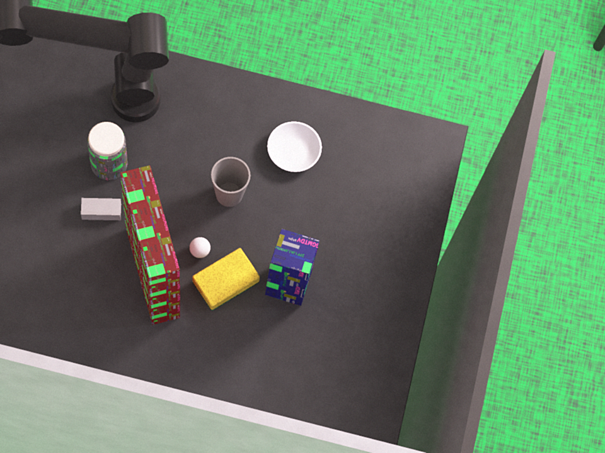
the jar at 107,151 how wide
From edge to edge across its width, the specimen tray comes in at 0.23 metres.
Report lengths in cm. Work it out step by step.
Depth ~ 292.2 cm
Edges: (89, 152), (126, 149)
Span in the image = sqrt((126 - 89)**2 + (152 - 149)**2) = 37 px
Focal length ~ 1540 px
Actual span = depth * span in the image / focal length = 292.2 * 37 / 1540 = 7.0 cm
